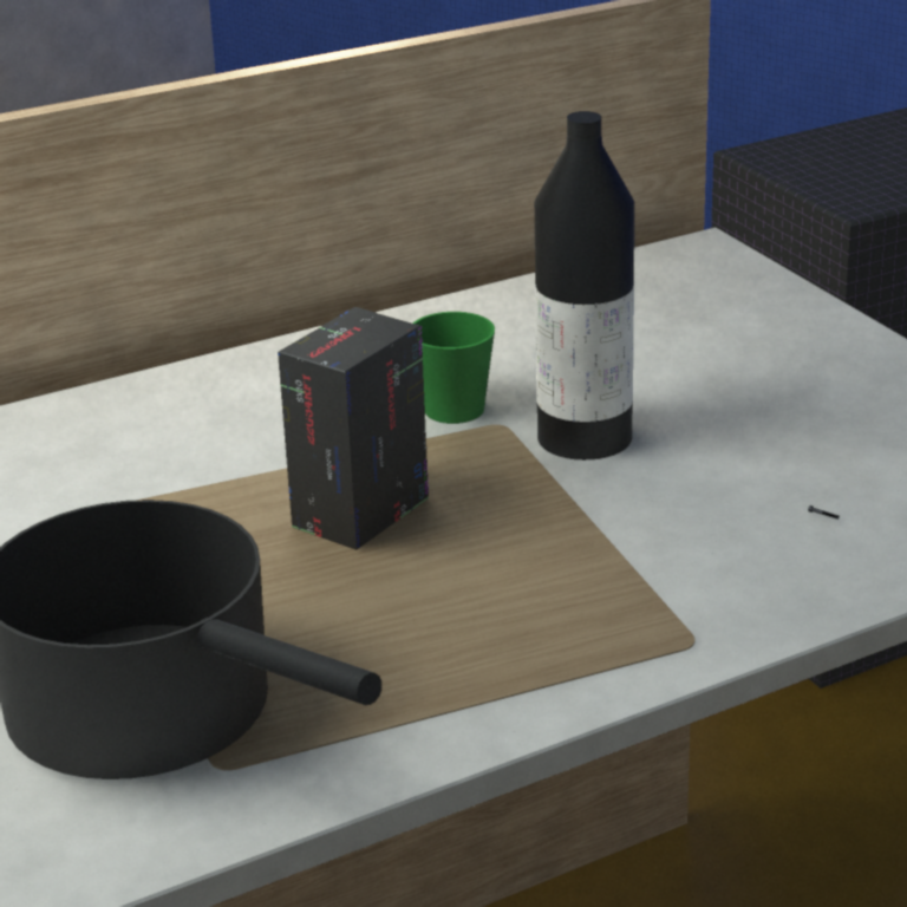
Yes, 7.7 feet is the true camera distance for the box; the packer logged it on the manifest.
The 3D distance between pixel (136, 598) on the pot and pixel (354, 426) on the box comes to 1 foot.
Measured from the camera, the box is 7.7 feet away.
